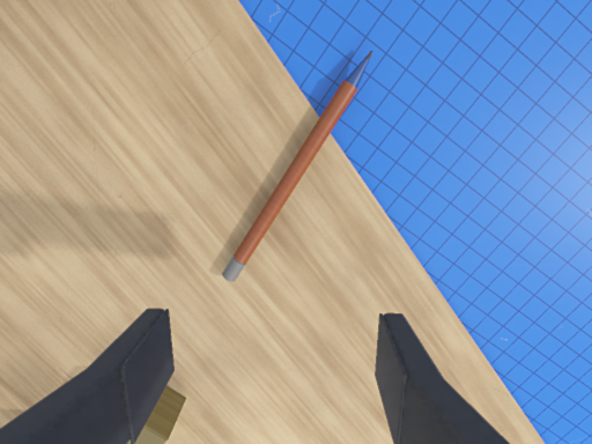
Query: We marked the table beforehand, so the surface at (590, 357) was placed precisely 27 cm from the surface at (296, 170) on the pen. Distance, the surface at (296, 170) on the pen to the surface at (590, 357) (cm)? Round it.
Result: It comes to 27 cm.
